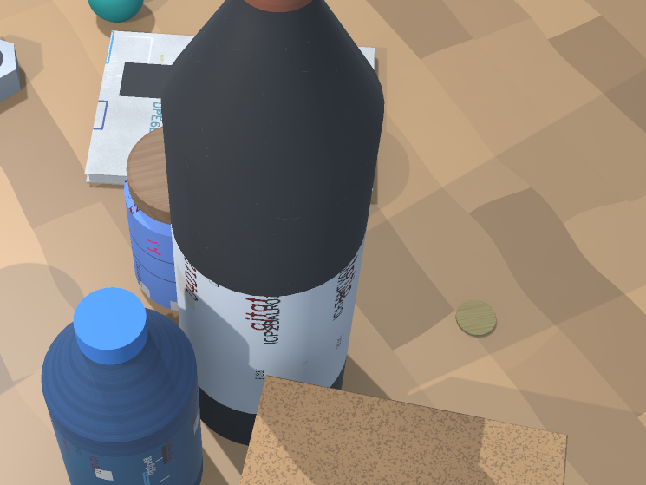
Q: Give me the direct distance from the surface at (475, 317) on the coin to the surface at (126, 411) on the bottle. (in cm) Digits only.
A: 24.7
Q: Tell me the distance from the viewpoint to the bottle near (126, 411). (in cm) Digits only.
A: 50.4
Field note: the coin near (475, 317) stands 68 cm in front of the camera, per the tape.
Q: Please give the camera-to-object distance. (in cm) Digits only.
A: 68
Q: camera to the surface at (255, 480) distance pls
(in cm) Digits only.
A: 51.5
